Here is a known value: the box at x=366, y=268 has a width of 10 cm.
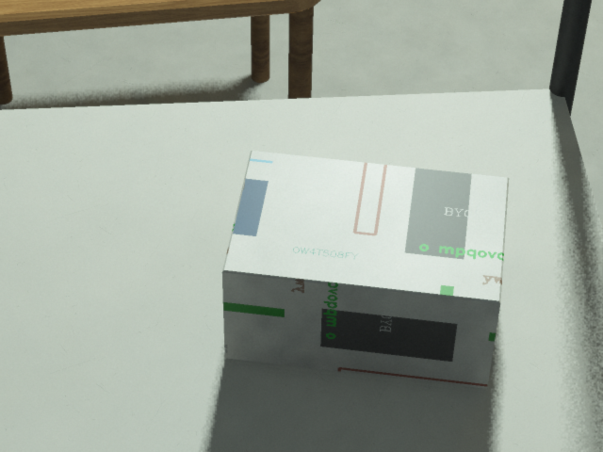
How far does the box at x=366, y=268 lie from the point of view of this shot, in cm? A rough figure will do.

57 cm

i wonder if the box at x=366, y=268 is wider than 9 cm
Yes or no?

Yes

